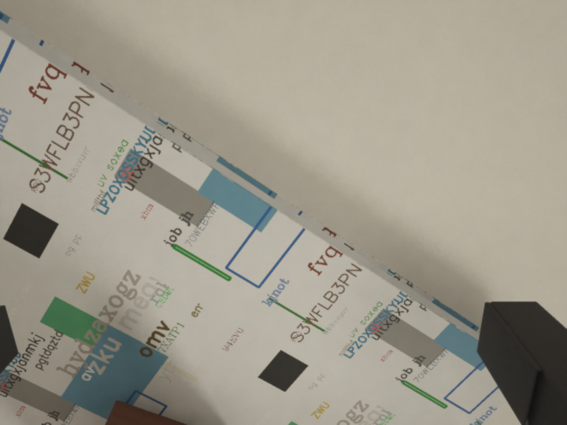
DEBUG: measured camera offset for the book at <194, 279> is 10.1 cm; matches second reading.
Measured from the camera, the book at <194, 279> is 10.1 cm away.
